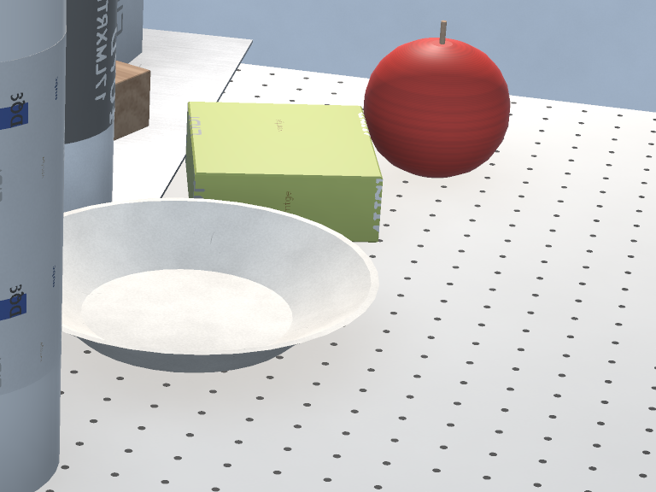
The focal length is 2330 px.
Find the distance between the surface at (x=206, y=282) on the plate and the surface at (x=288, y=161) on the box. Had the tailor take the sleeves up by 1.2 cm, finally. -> about 8.1 cm
